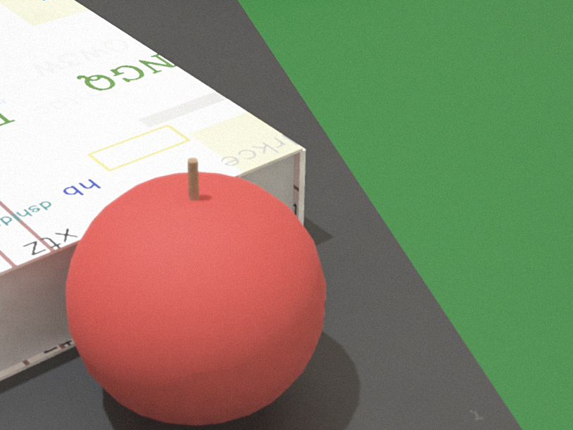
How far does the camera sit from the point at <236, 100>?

approx. 436 millimeters

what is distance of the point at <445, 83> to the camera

approx. 450 millimeters

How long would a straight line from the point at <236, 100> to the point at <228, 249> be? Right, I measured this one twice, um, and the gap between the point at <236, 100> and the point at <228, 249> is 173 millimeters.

173 millimeters

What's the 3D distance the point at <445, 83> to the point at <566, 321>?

approx. 139 millimeters

